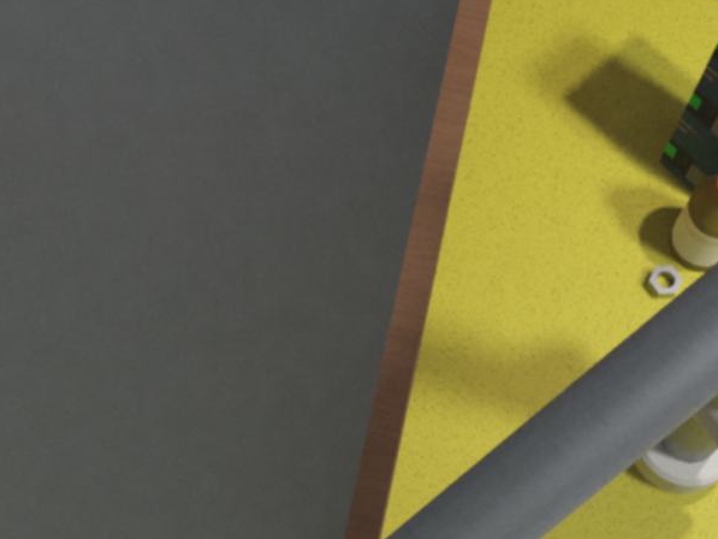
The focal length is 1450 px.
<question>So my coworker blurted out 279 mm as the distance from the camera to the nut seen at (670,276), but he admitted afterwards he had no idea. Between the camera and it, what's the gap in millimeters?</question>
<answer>about 1292 mm</answer>
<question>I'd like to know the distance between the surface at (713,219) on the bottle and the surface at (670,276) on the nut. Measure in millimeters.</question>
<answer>about 92 mm</answer>
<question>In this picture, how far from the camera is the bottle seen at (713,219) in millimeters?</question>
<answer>about 1215 mm</answer>
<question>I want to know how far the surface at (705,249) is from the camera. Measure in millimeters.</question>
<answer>about 1256 mm</answer>
